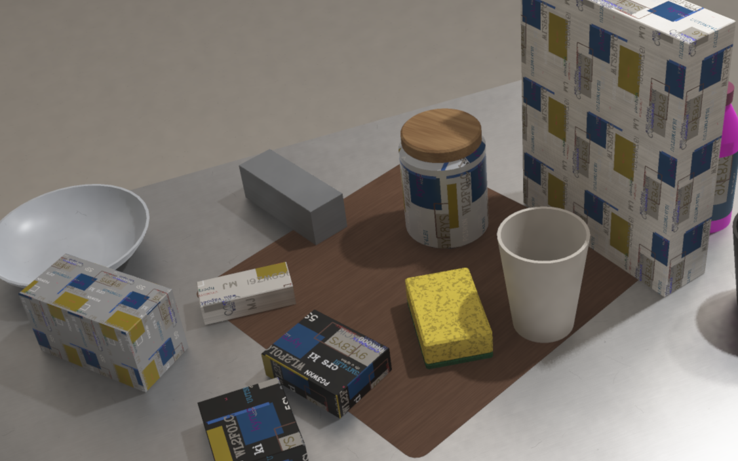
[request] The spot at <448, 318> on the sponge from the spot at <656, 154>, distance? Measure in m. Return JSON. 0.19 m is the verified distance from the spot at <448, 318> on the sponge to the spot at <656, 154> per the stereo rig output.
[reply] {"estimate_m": 0.19}
